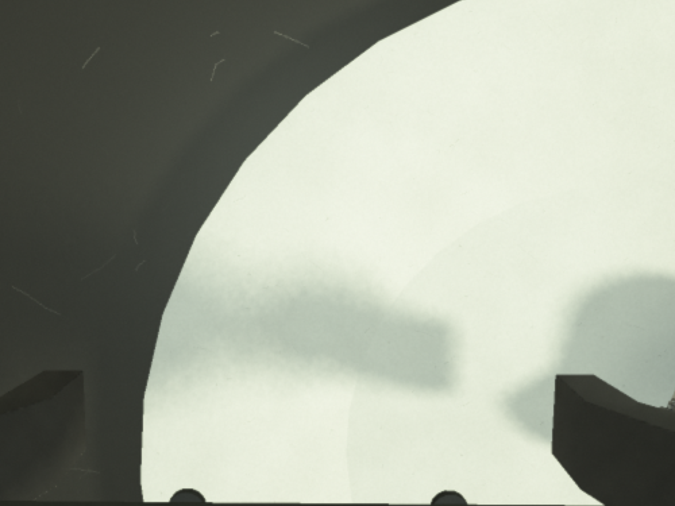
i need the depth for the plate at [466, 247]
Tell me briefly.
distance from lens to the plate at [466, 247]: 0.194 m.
0.194 m.
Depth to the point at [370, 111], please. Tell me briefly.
Depth: 0.176 m.
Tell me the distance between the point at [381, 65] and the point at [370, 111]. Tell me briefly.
0.013 m
